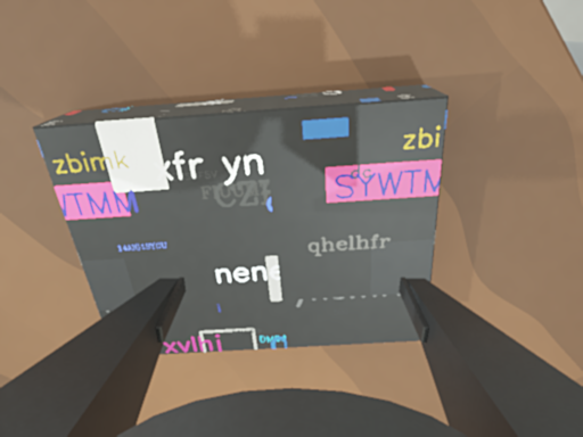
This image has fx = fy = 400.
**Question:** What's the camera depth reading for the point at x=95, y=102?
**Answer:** Around 0.178 meters

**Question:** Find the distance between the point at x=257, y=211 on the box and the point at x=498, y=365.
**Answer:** Around 0.108 meters

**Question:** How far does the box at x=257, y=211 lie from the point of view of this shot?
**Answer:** Around 0.166 meters

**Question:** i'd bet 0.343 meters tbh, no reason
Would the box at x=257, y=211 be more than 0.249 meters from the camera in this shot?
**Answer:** No

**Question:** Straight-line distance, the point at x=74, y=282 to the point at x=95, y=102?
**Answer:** Around 0.101 meters

